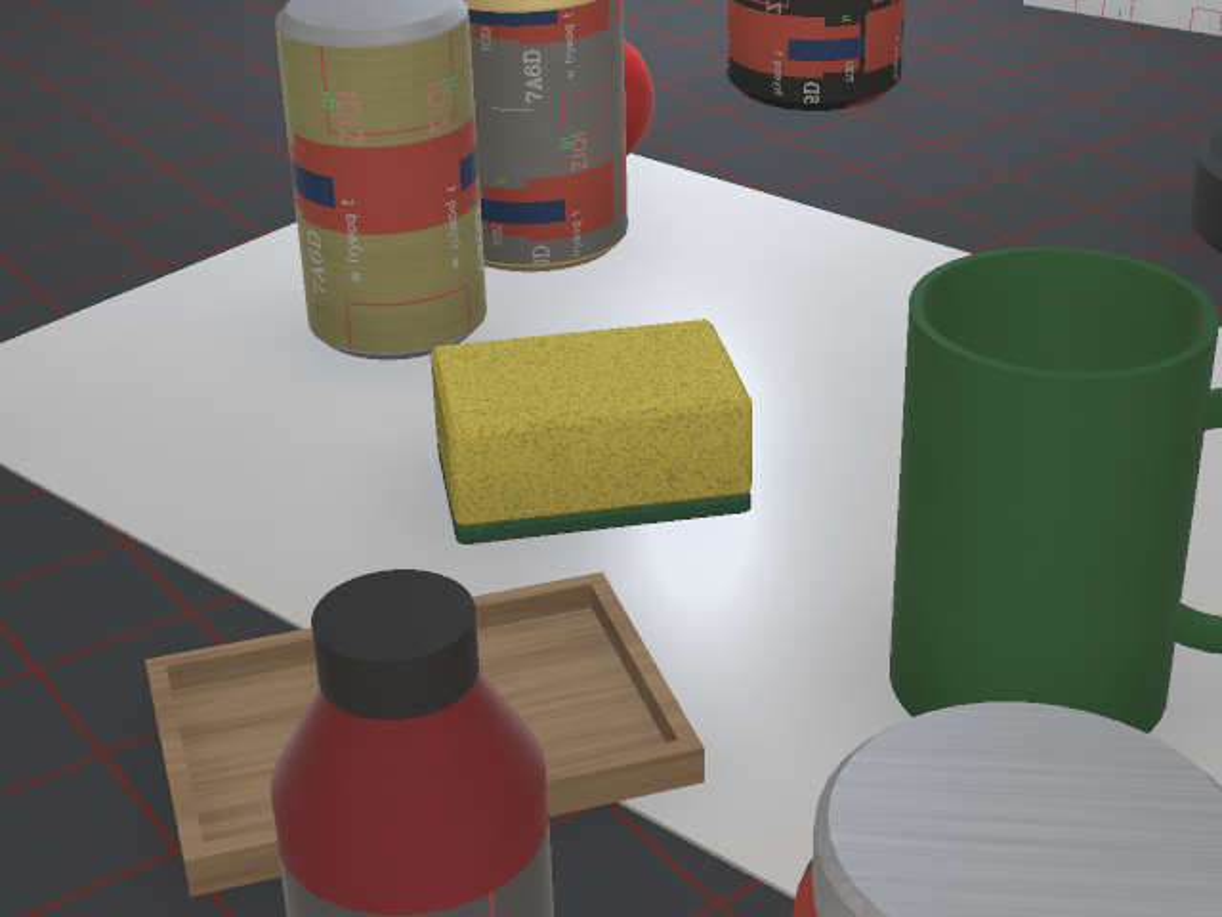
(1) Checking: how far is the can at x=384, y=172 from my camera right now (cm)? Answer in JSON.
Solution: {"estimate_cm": 68.3}
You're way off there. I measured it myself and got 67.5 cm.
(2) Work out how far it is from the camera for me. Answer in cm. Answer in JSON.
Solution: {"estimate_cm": 67.5}
